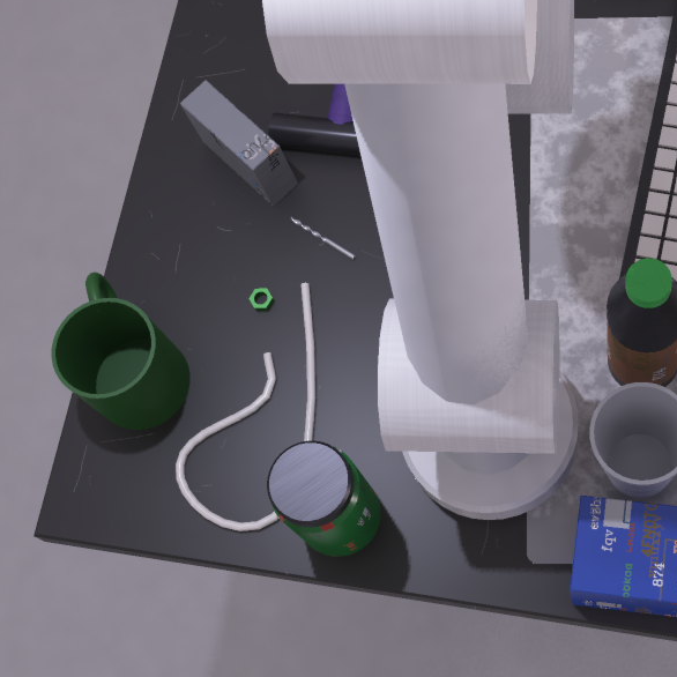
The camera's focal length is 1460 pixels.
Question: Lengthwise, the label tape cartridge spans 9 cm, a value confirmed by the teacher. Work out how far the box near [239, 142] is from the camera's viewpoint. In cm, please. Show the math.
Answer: Real size ≈ 10.6 cm
Opposite edges: (189, 96), (290, 189)
Size in the image = √((290 − 189)² + (189 − 96)²) = 137 px
Distance from the camera = focal length × real size / size in the image = 1460 × 10.6 / 137 = 113.0 cm
